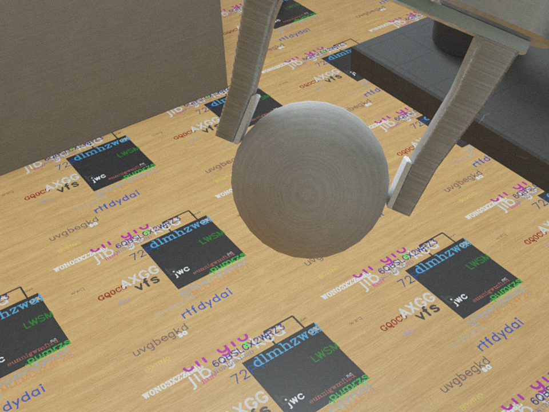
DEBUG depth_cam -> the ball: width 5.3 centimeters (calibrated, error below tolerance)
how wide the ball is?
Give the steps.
Real size ≈ 5.3 cm (your figure)
No estimate is needed, so the answer is 5.3 cm.
